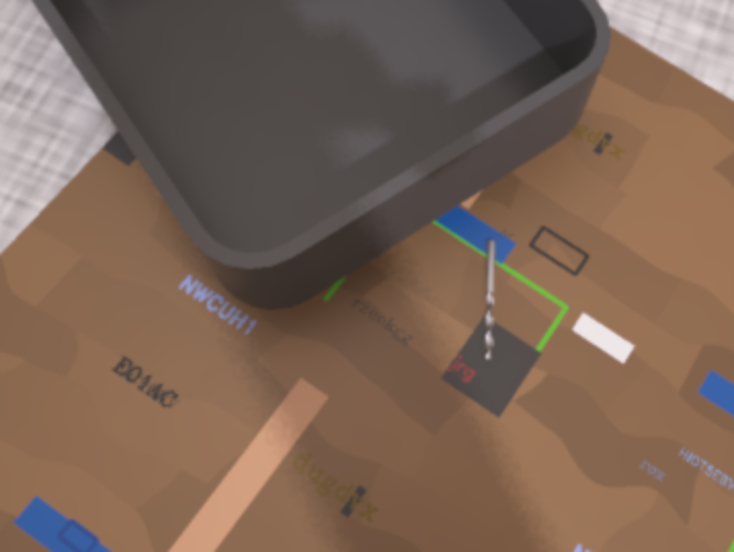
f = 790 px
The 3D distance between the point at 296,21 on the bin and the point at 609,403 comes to 0.24 metres.
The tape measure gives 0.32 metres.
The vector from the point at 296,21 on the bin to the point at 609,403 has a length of 0.32 metres.
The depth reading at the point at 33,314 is 0.48 metres.
